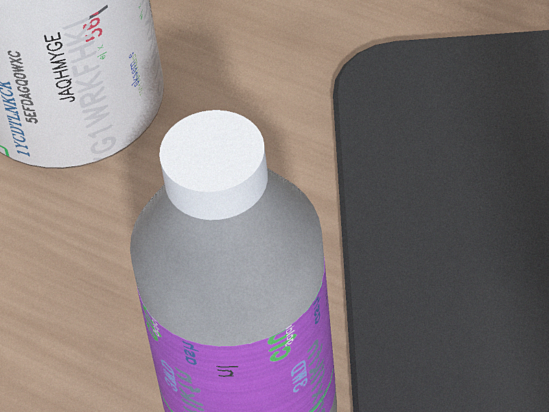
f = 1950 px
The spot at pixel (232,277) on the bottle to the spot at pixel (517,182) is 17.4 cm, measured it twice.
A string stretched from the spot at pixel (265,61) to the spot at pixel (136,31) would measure 7.6 cm.
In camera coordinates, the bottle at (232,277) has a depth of 56.7 cm.
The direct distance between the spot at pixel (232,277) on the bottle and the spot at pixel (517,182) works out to 17.4 cm.
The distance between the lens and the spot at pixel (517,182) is 70.6 cm.
